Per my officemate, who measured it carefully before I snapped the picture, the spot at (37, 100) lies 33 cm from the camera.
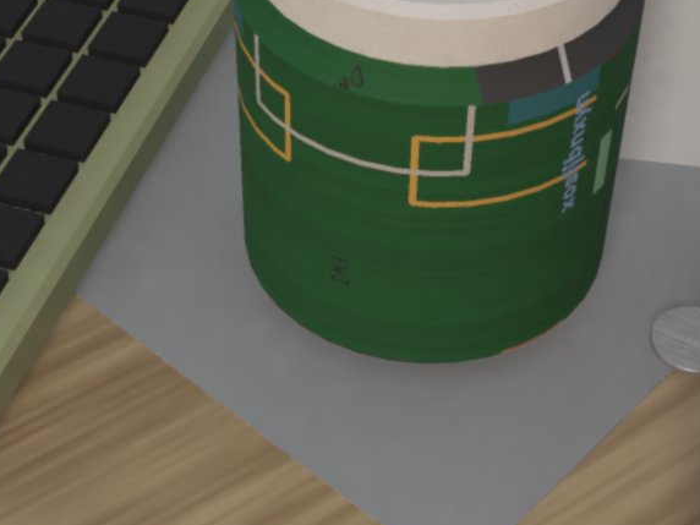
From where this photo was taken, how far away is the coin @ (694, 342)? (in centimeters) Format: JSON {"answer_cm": 30.4}
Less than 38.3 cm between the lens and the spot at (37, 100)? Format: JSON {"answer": true}
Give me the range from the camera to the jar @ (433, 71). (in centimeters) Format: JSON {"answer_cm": 25.2}
